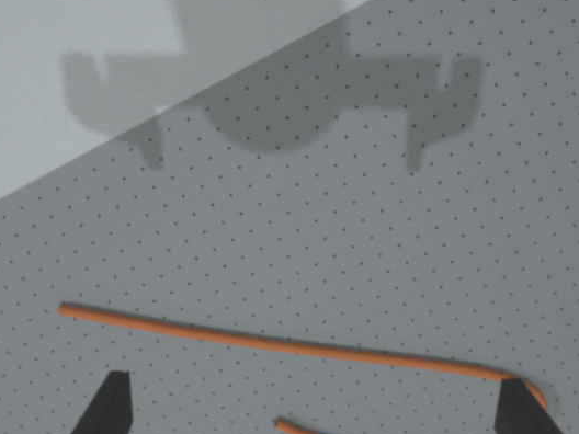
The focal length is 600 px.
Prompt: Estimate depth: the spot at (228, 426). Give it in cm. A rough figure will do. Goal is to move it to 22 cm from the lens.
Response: 31 cm.

